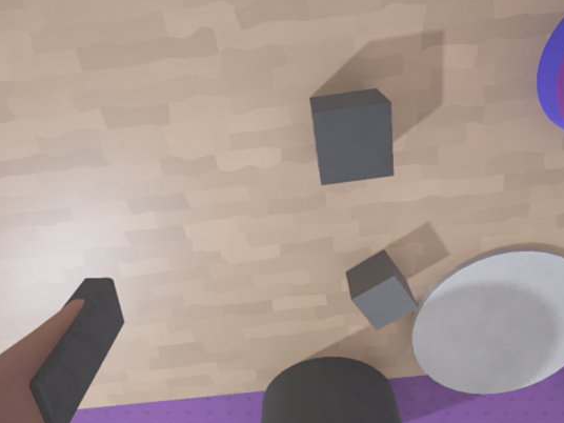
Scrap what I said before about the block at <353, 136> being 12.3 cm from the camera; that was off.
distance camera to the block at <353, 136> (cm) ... 15.6
